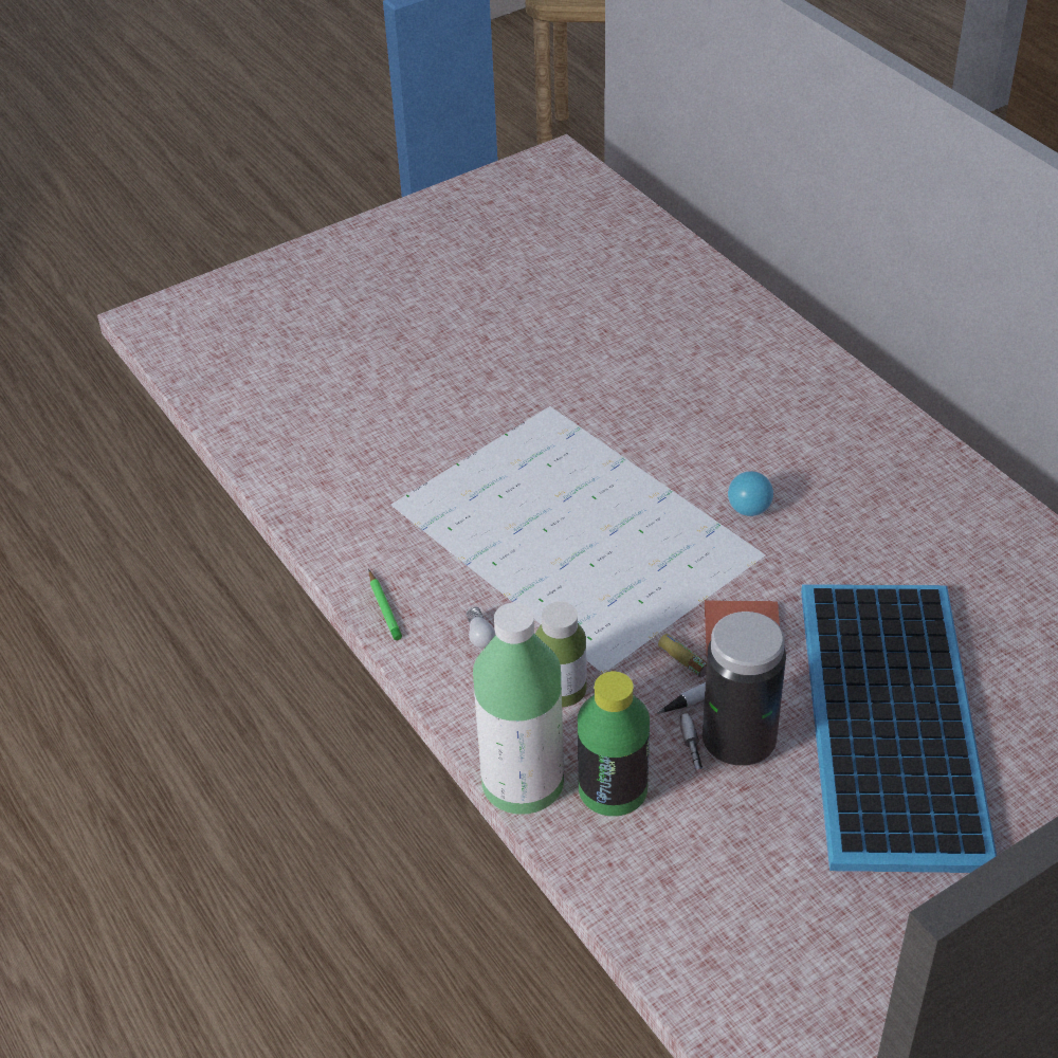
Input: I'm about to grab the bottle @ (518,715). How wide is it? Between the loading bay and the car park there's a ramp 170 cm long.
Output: Close to 7 cm.
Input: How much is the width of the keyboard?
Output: 13 cm wide.
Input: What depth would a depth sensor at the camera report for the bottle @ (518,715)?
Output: Estimated at 132 cm.
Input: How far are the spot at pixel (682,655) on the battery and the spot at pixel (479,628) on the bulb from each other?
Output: ~18 cm
